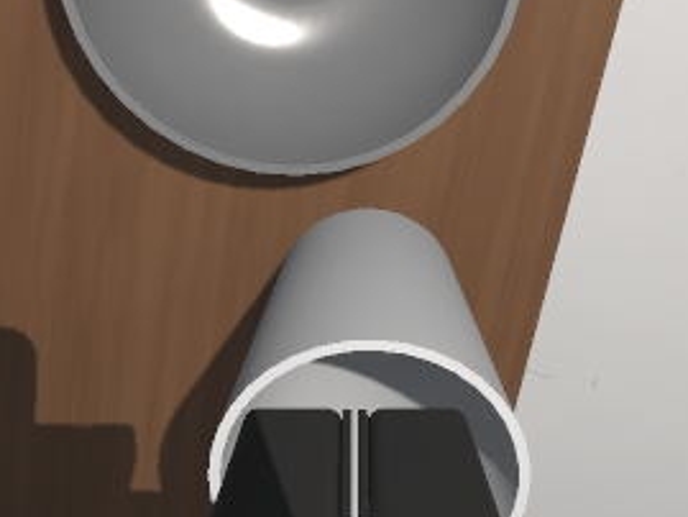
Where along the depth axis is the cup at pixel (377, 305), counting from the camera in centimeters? approx. 35.5cm
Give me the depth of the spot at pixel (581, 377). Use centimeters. approx. 46.7cm
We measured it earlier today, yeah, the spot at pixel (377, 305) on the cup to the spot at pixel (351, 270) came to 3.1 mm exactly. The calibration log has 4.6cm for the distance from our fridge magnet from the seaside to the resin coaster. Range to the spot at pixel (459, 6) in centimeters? approx. 38.9cm
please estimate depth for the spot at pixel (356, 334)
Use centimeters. approx. 33.7cm
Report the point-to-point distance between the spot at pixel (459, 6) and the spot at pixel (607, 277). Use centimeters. approx. 11.5cm
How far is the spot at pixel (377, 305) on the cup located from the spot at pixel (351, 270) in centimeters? Roughly 3.1cm. The 3.1 mm figure must have the wrong number or unit.
